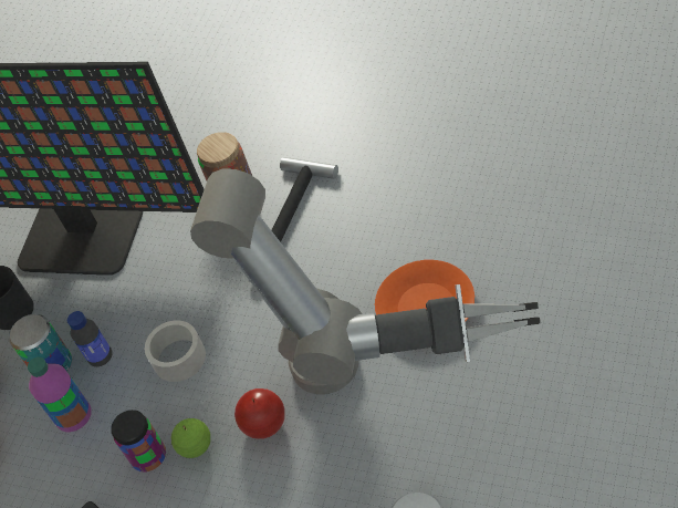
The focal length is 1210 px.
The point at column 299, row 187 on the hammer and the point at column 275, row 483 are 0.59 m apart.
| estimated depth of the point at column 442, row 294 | 2.05 m. |
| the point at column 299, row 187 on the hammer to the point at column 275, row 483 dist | 0.59 m. |
